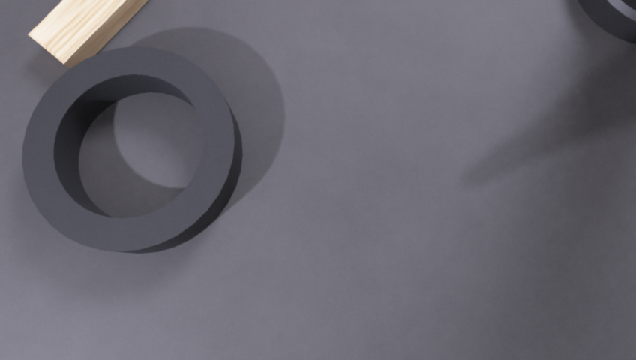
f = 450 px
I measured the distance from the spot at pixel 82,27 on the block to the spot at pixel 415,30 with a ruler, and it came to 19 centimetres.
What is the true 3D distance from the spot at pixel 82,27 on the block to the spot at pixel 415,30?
19 centimetres
